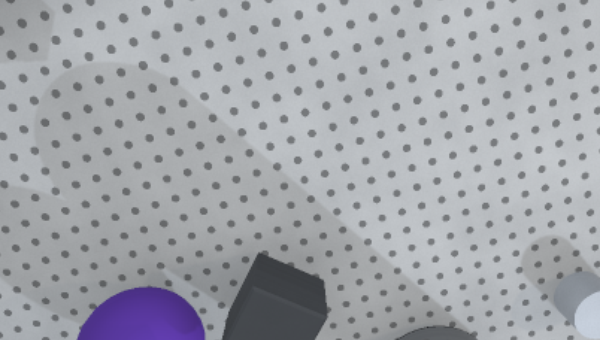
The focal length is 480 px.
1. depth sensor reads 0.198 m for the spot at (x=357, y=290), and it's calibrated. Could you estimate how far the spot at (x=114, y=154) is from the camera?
0.183 m
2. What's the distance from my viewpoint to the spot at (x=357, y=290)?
0.198 m
